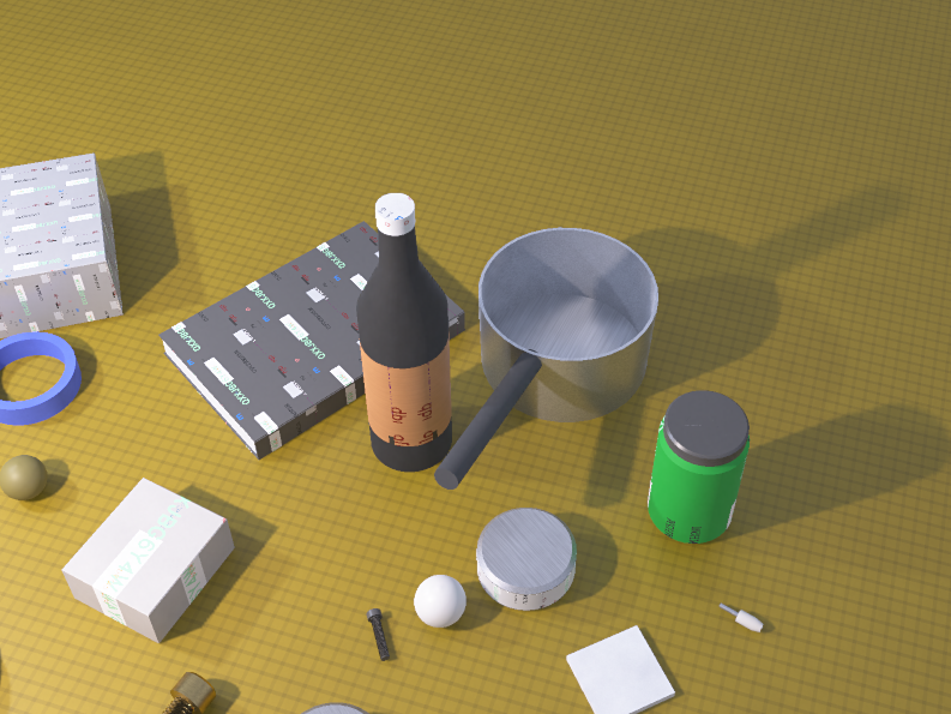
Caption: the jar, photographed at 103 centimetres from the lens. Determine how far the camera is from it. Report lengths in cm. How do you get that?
Distance = 103.0 cm (from the question)
There's nothing to calculate: the depth is 103.0 cm.
